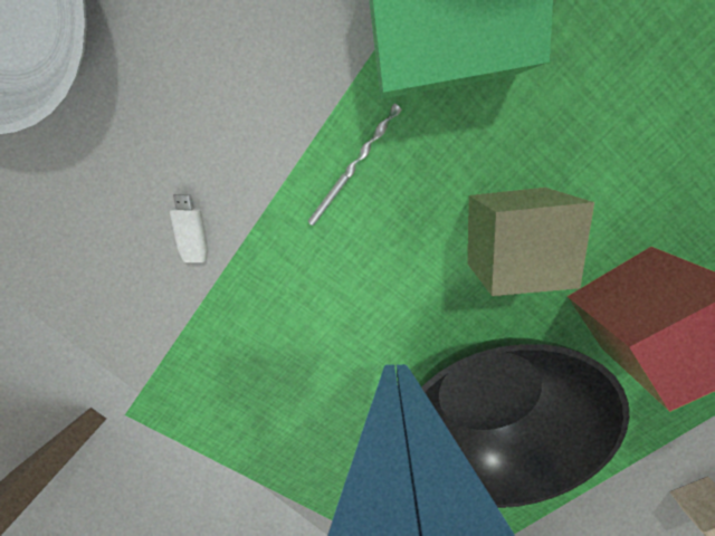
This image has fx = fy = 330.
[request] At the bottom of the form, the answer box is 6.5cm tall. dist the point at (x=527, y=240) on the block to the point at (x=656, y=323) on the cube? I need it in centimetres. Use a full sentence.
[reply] In the real scene, the point at (x=527, y=240) on the block and the point at (x=656, y=323) on the cube are separated by 6.4cm, point to point.
